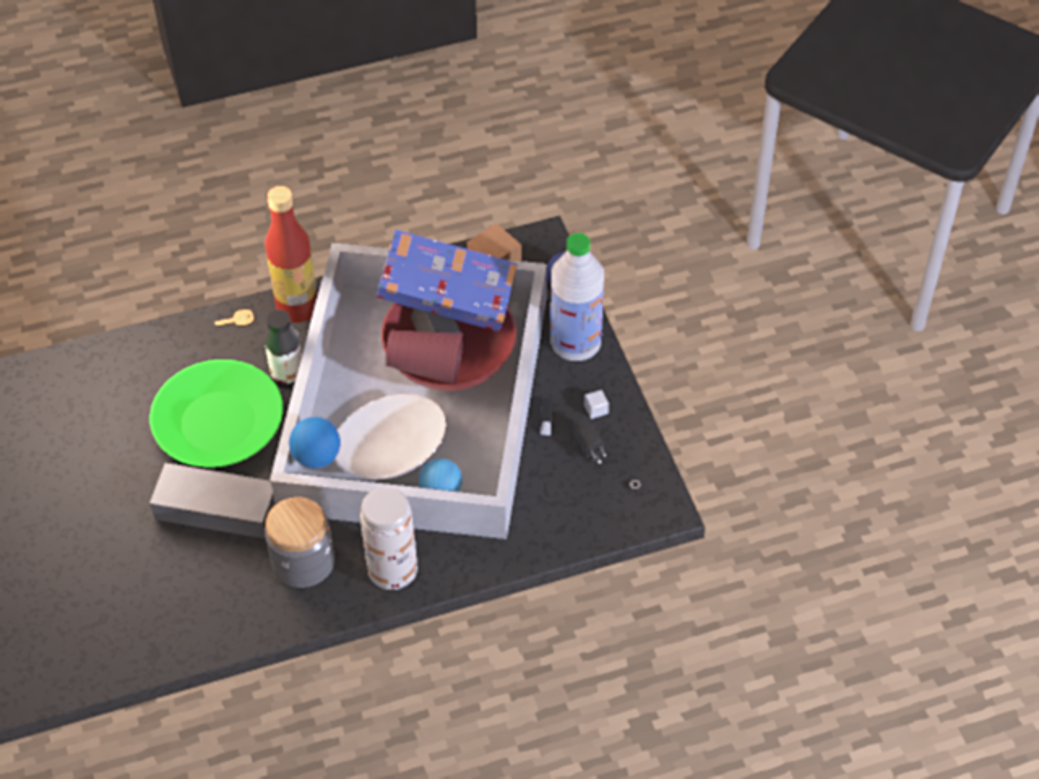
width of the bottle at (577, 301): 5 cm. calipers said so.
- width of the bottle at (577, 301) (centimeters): 5
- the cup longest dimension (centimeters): 8
